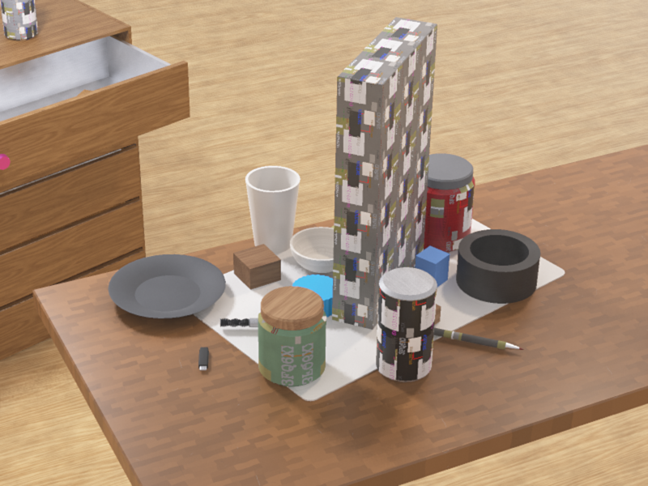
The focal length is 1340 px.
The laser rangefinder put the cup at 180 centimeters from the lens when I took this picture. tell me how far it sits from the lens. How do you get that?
Depth = 180.0 cm (from the question)
There's nothing to calculate: the depth is 180.0 cm.
